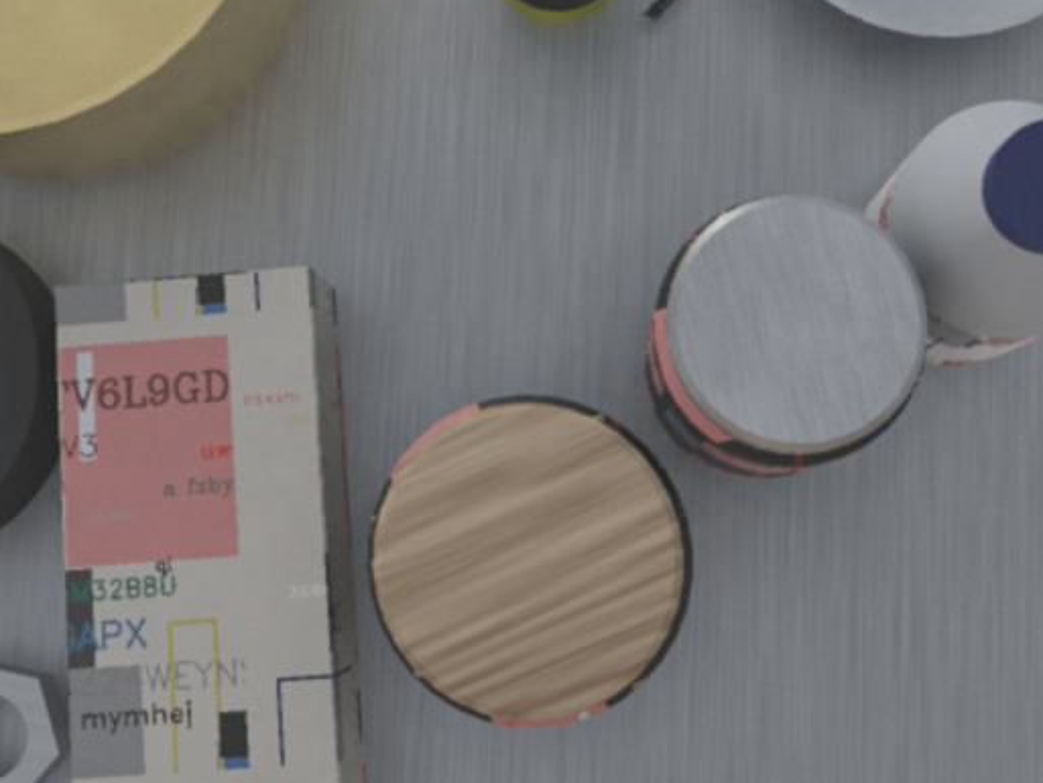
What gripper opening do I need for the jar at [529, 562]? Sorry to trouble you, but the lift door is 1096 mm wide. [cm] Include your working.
Depth: about 53.7 cm
Endpoints: (369, 561), (692, 561)
Size in the image = 692 - 369 = 323 px
Focal length: about 2160 px
Physical size = depth * size in the image / focal length = 53.7 * 323 / 2160 = 8.0 cm
